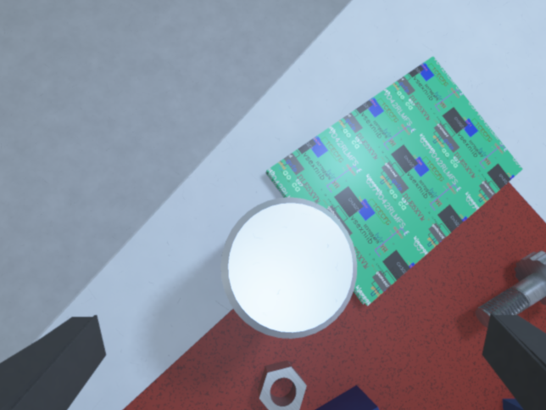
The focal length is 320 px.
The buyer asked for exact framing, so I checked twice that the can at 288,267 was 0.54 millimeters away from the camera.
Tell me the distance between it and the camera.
0.54 millimeters can't be right. It looks like about 166 millimeters.
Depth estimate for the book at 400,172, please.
~291 millimeters
